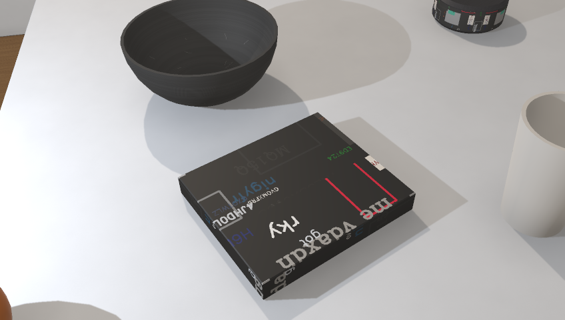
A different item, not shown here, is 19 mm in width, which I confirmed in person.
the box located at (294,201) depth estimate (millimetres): 423
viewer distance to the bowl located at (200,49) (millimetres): 599
